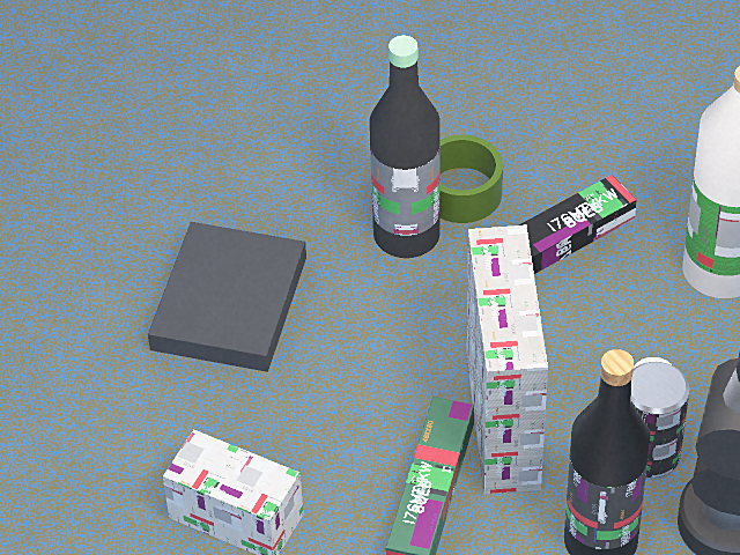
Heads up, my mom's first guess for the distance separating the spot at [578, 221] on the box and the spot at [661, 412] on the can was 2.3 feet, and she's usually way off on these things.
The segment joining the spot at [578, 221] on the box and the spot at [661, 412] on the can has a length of 1.1 feet.
